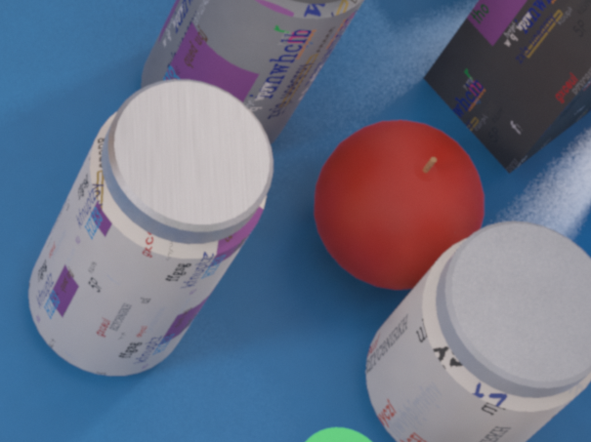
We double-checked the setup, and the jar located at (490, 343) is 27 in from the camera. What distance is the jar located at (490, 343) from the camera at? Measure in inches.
27 in
